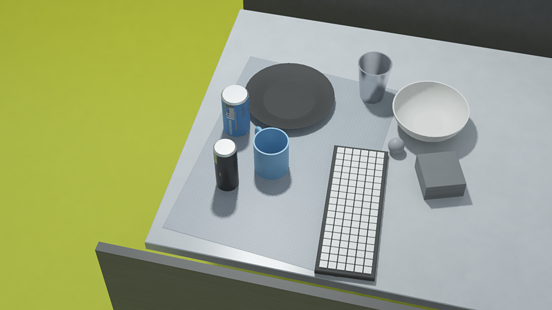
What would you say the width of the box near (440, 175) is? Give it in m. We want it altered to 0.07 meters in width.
0.1 meters.
